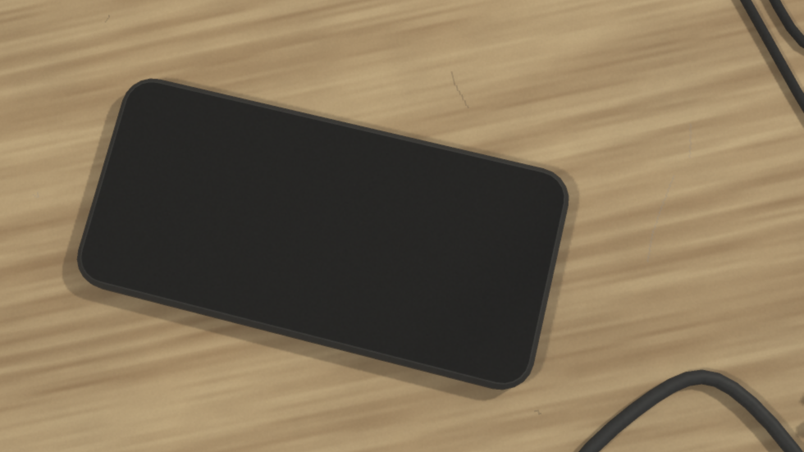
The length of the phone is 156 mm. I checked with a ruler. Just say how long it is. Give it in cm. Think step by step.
Actual span ≈ 15.6 cm (from the question)
No estimate is needed, so the answer is 15.6 cm.
